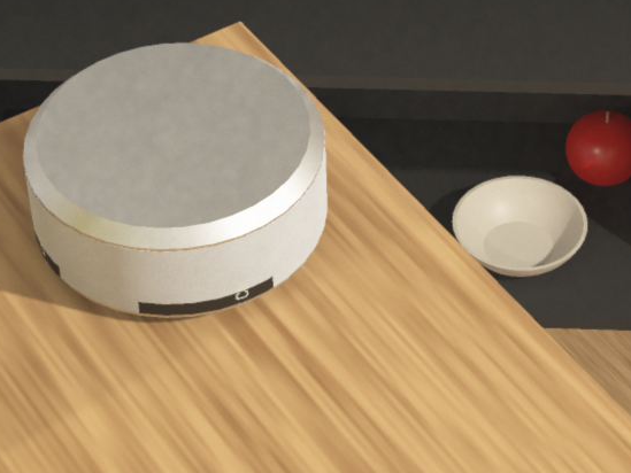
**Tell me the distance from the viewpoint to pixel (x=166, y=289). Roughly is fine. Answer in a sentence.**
The distance from the camera to pixel (x=166, y=289) is 61 cm.

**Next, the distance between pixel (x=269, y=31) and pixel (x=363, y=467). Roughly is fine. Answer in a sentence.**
The segment joining pixel (x=269, y=31) and pixel (x=363, y=467) has a length of 110 cm.

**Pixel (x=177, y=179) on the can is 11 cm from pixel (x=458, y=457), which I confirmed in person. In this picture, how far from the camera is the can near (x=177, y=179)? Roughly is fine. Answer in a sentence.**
The camera is separated from the can near (x=177, y=179) by 62 cm.

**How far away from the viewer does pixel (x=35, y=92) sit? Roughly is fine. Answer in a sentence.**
Pixel (x=35, y=92) has a depth from the camera of 201 cm.

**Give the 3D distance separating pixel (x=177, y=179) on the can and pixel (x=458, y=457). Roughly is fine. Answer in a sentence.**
From pixel (x=177, y=179) on the can to pixel (x=458, y=457) it is 11 cm.

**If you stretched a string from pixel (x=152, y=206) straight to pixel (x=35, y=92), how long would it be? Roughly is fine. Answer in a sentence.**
The distance from pixel (x=152, y=206) to pixel (x=35, y=92) is 141 cm.

